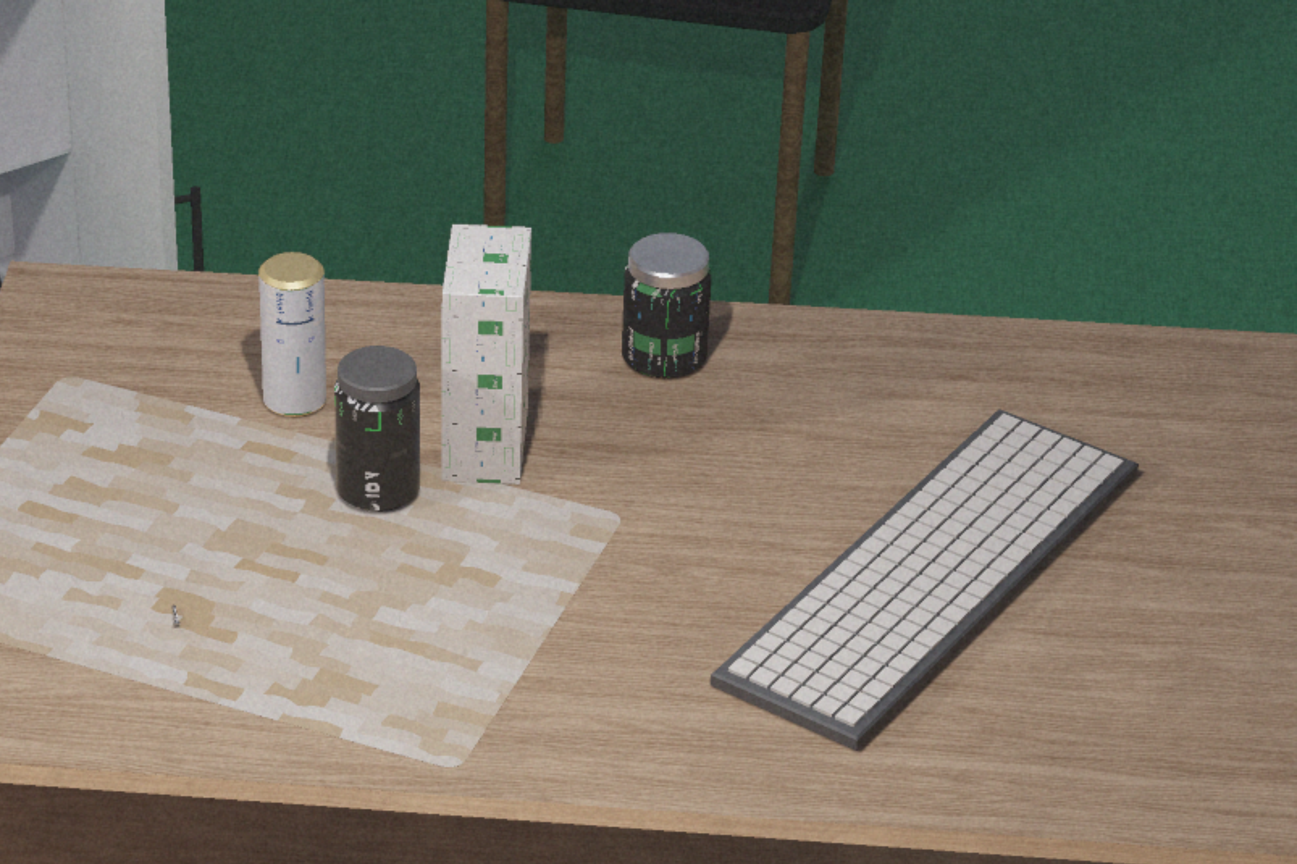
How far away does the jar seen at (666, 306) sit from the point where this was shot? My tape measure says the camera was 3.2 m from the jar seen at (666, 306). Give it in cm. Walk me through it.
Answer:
Distance from the camera = 320.0 cm, as given
There's nothing to calculate: the depth is 320.0 cm.
